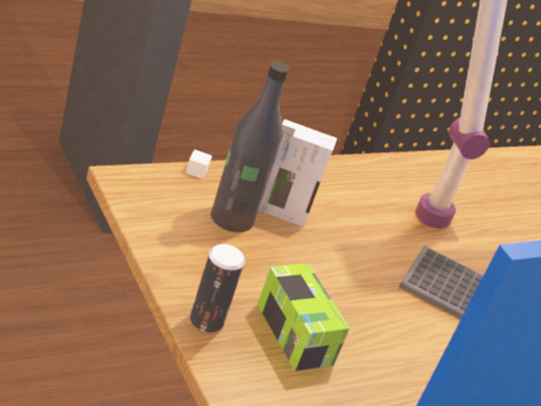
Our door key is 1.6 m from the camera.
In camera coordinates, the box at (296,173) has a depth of 1.79 m.
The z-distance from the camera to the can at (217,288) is 1.52 m.
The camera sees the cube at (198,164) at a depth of 1.87 m.
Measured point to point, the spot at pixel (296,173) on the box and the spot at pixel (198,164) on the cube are 0.18 m apart.
